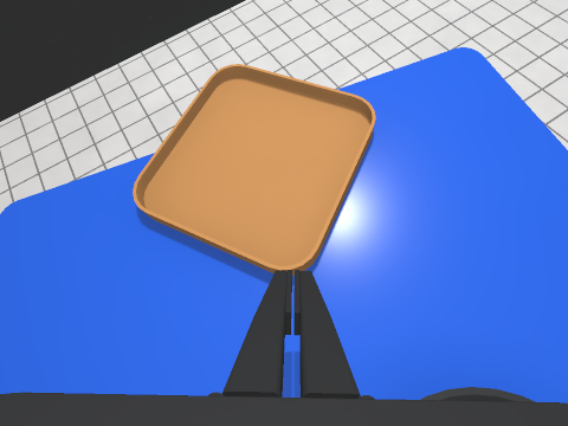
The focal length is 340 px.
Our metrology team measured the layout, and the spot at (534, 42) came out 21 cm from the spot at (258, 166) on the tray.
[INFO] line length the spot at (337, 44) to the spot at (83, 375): 26.2 cm
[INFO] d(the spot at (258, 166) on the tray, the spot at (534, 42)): 21 cm
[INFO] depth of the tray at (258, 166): 20.9 cm
